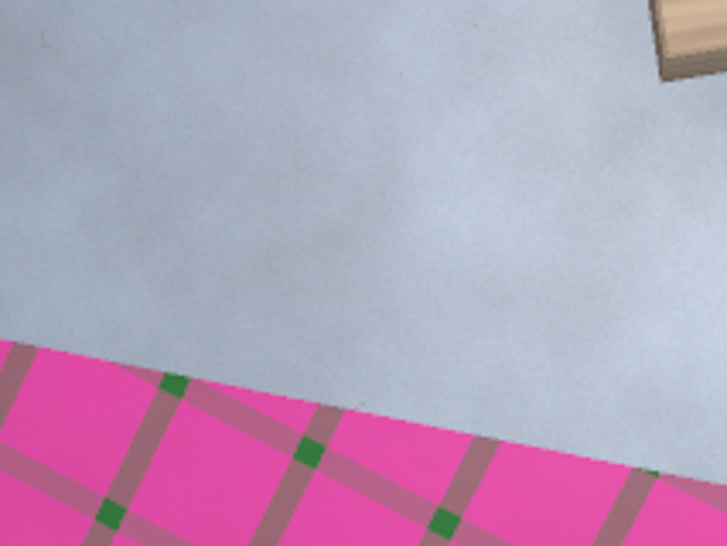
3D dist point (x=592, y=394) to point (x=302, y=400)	6 cm
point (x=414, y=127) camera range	28 cm
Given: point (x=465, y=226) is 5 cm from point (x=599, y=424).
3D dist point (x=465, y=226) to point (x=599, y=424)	5 cm
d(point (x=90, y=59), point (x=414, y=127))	7 cm
